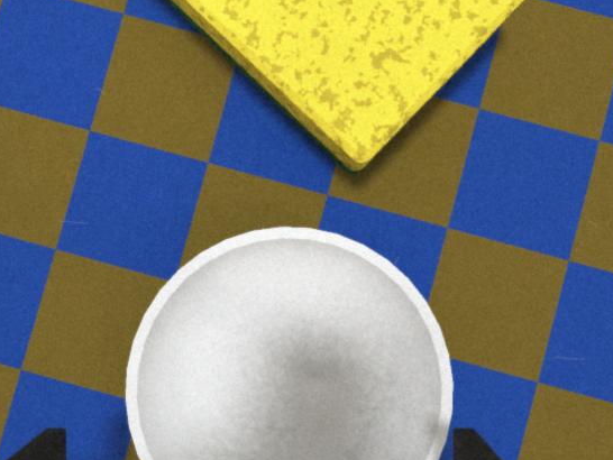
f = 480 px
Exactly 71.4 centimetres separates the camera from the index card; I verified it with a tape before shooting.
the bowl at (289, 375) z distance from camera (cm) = 14.8
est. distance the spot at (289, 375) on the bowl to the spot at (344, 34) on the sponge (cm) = 10.1
